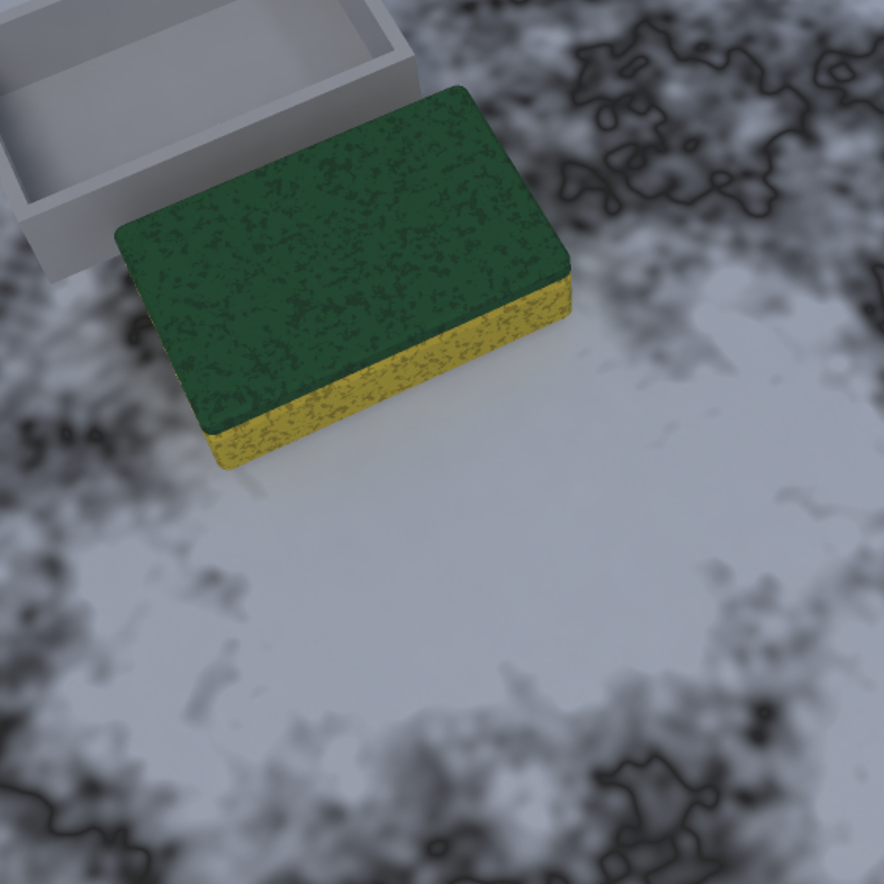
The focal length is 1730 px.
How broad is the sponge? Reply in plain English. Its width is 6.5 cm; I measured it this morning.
6.5 cm wide.
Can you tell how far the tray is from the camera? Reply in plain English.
It's 46.9 cm away.
